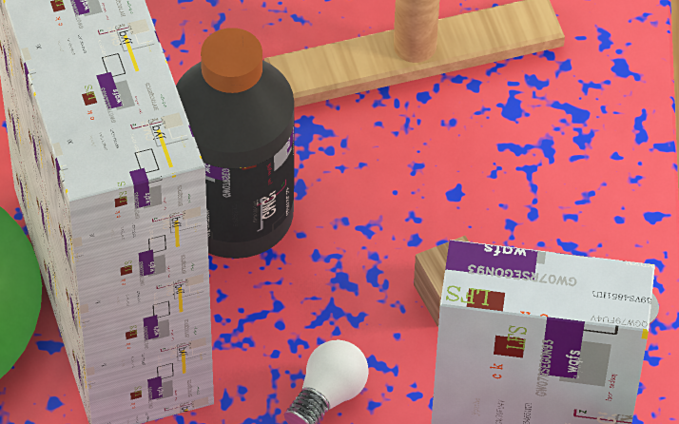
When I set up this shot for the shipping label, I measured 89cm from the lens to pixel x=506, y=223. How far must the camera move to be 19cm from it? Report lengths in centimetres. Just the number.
70

